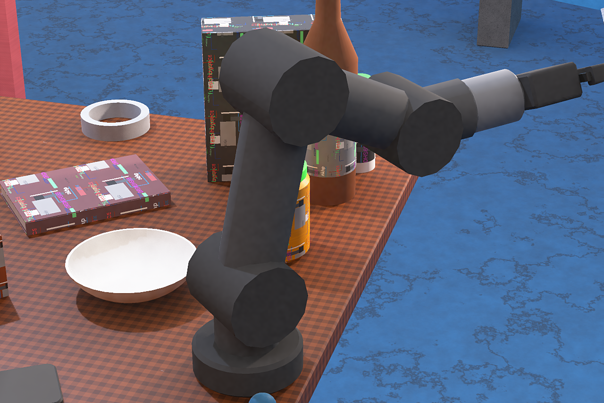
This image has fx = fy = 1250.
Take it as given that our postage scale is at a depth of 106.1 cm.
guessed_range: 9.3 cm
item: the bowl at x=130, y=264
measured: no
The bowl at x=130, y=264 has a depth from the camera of 145.9 cm.
